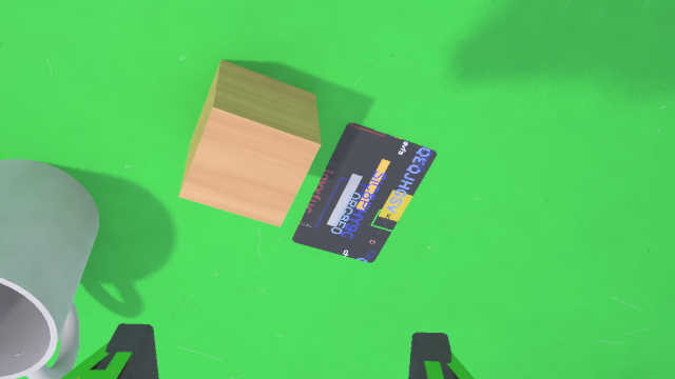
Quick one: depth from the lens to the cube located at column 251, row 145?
0.283 m

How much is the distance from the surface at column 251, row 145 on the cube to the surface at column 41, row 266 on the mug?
0.11 m

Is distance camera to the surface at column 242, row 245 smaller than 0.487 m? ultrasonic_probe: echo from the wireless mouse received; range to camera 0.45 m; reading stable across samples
Yes

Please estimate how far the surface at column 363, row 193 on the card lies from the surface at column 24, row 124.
0.18 m

